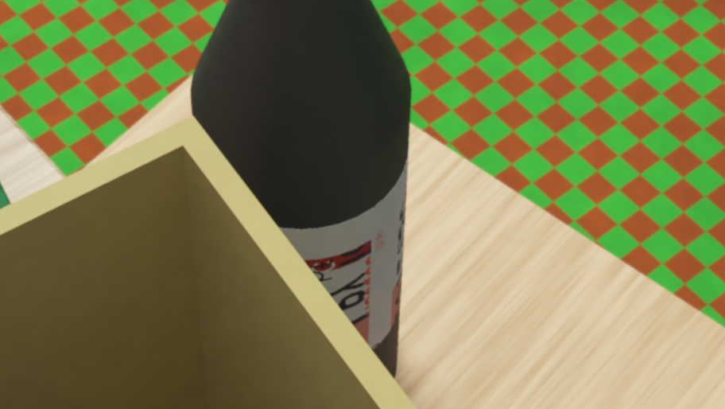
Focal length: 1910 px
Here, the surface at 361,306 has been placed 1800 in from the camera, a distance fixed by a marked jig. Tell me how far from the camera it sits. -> That 1800 in doesn't fit this picture. I'd estimate 22 in.
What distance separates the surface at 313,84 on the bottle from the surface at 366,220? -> approx 2.2 in
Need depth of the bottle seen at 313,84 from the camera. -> I'd estimate 19 in.
